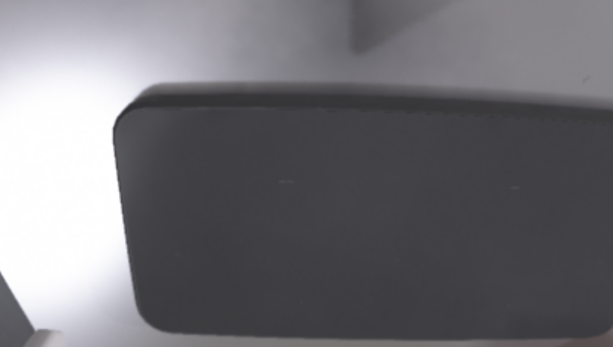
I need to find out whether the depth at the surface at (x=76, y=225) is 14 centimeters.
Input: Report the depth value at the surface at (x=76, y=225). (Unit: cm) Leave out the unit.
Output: 17.6
